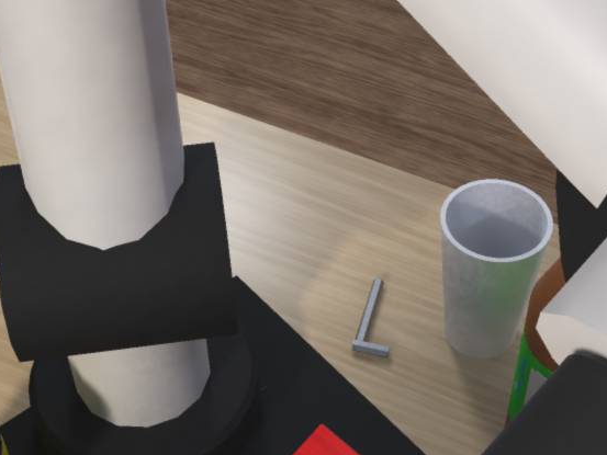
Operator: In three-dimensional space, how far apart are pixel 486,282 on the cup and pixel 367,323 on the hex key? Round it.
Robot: Straight line: 11 centimetres.
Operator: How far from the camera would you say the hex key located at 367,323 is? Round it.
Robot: The depth is 78 centimetres.
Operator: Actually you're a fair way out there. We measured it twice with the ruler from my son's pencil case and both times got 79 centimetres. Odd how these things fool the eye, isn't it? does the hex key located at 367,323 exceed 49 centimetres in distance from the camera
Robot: Yes.
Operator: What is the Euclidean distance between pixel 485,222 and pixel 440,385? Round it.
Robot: It comes to 11 centimetres.
